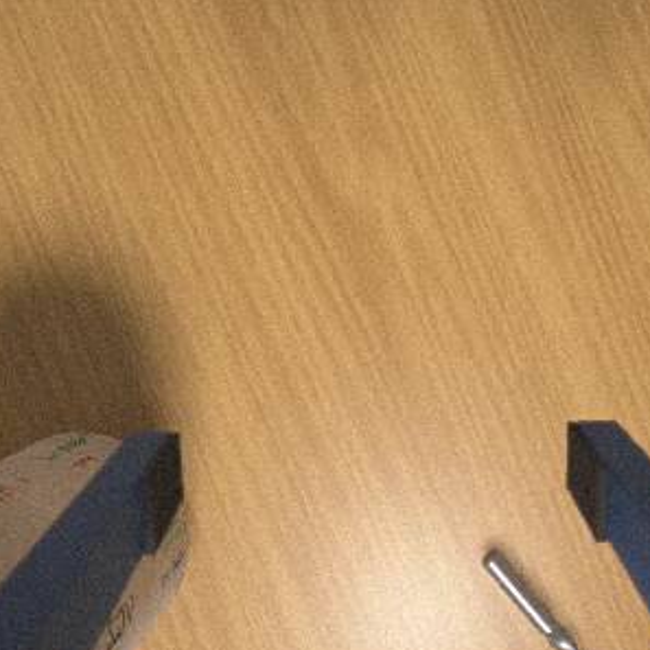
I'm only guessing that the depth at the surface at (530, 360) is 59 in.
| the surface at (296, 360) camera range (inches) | 11 |
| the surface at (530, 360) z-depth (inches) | 10 |
